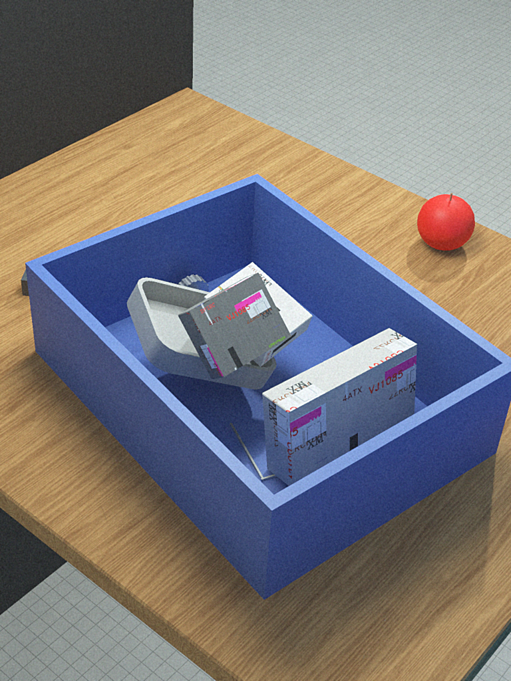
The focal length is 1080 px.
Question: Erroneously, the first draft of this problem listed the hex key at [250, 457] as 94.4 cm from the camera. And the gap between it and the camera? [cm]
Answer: 106.1

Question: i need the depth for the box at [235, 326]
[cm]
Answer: 102.3

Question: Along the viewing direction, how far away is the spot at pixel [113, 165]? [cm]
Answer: 146.2

